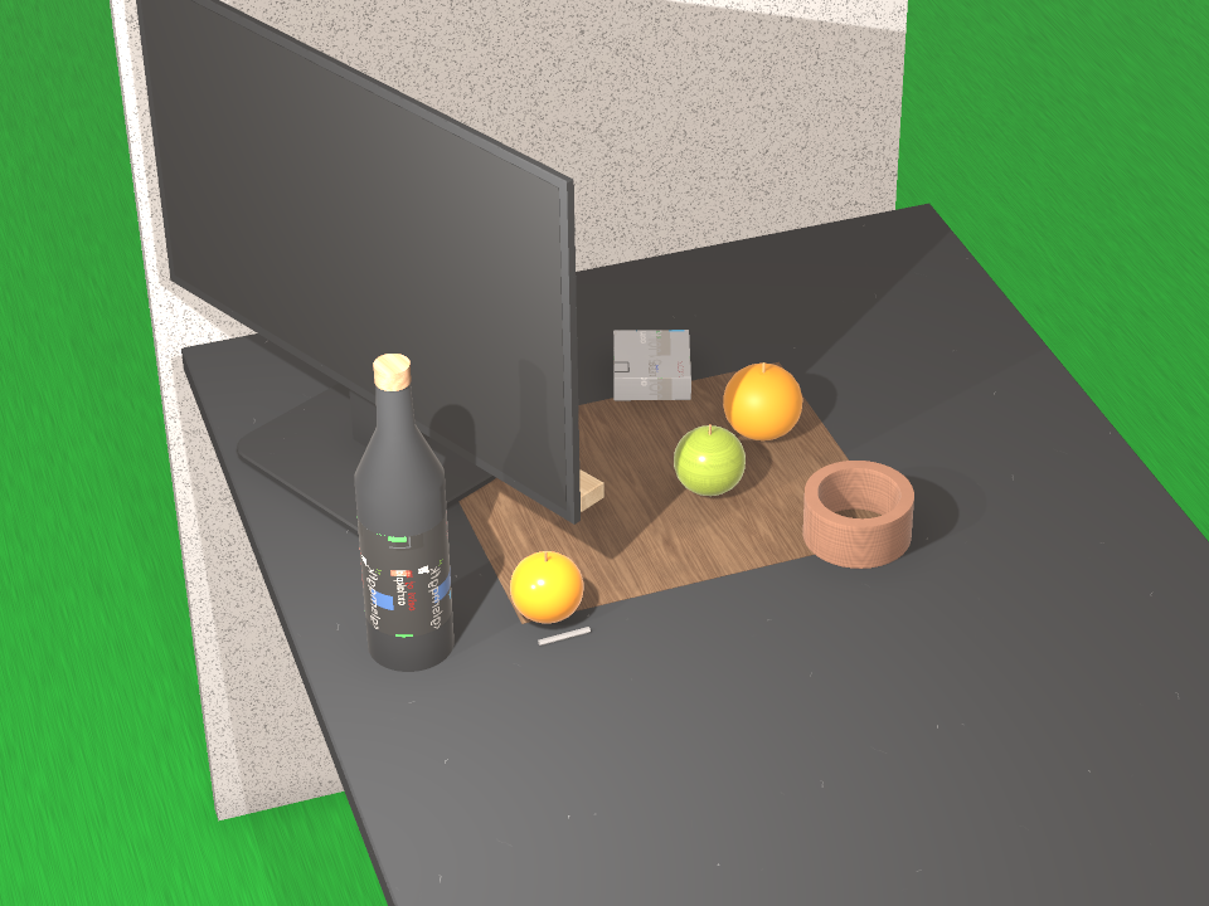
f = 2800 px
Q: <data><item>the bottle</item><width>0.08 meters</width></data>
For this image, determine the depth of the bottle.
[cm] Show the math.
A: True span = 8.0 cm (from the question)
Opposite edges: (358, 516), (446, 509)
Apparent span = √((446 − 358)² + (516 − 509)²) = 88 px
Distance from the camera = focal length × true span ÷ apparent span = 2800 × 8.0 ÷ 88 = 254.5 cm
